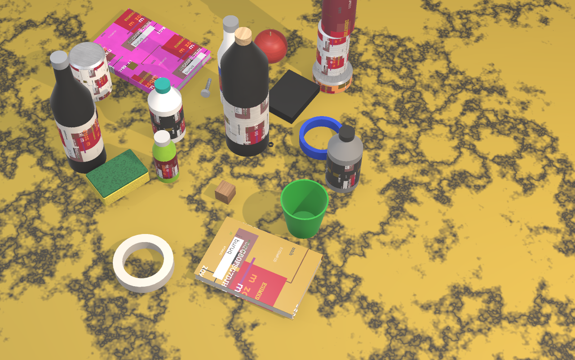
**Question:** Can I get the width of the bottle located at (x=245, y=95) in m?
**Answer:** 0.08 m.

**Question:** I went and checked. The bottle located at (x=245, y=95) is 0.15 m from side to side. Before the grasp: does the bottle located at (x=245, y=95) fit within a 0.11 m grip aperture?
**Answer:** No.

